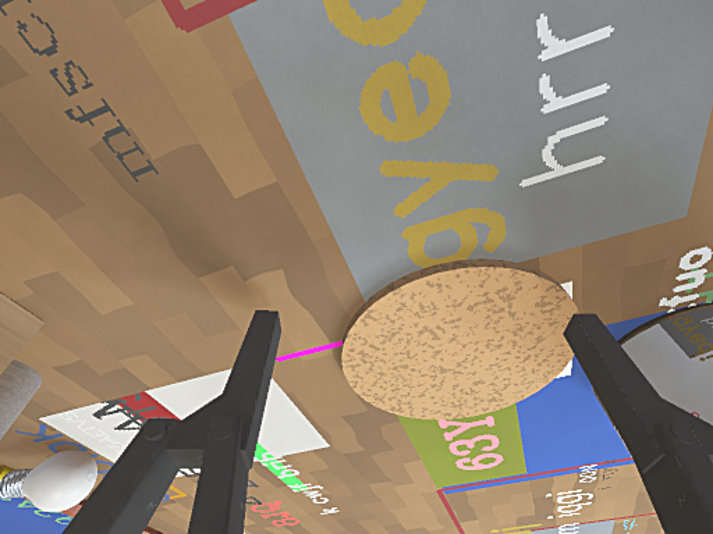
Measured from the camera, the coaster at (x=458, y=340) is 13.1 centimeters away.
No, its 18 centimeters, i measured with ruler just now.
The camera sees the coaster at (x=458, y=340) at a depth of 18 centimeters.
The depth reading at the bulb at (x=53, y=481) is 22.3 centimeters.
